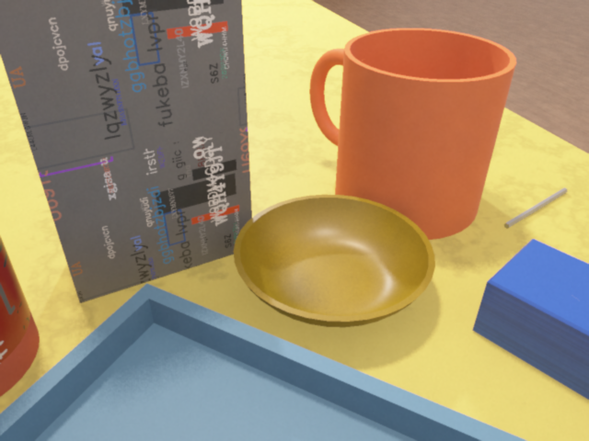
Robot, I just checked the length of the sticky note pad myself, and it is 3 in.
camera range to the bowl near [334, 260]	10.7 in.
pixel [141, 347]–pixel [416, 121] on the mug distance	6.5 in.
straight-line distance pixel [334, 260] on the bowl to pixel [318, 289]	0.9 in.
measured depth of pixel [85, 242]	9.1 in.
